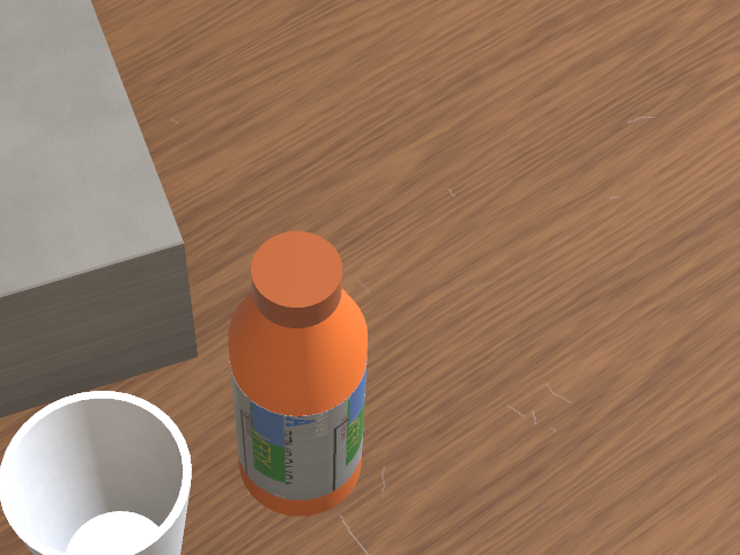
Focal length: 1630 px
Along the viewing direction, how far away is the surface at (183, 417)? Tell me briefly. Somewhere near 26 inches.
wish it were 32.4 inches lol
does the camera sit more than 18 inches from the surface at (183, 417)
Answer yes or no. Yes.
